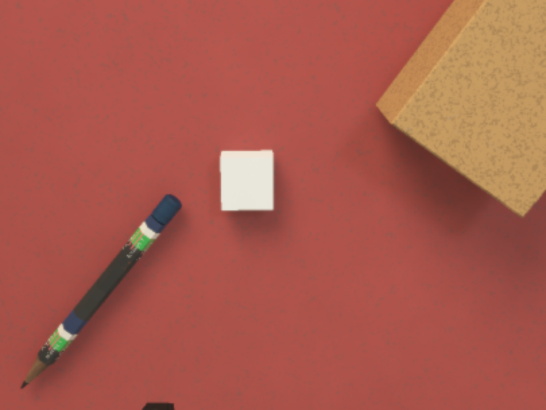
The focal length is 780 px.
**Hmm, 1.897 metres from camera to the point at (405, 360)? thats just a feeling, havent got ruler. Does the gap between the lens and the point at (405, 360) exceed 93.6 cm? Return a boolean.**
False

